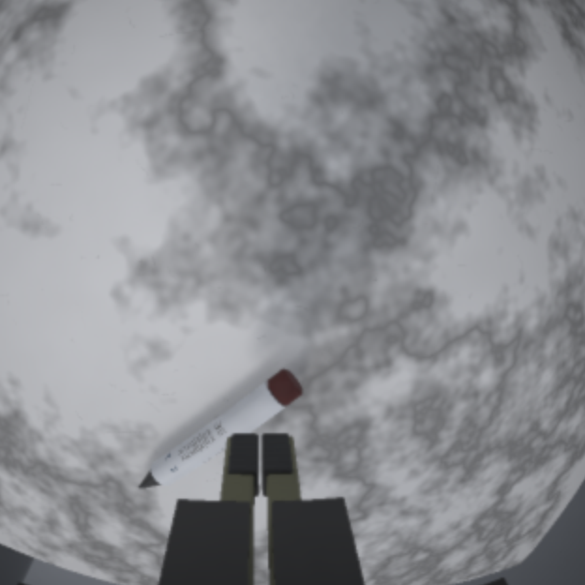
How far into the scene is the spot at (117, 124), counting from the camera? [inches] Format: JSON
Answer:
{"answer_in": 4.1}
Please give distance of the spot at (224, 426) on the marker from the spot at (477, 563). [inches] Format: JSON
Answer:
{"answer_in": 10.2}
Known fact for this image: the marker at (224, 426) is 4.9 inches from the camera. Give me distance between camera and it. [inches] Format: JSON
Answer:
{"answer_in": 4.9}
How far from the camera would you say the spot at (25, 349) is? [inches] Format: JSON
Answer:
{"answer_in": 4.6}
